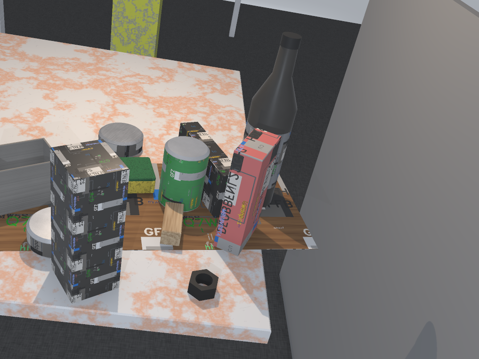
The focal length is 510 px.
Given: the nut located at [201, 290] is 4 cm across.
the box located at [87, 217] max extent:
21.7 cm
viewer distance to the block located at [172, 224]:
83 cm
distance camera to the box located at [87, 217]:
62.9 cm
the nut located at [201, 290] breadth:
4 cm
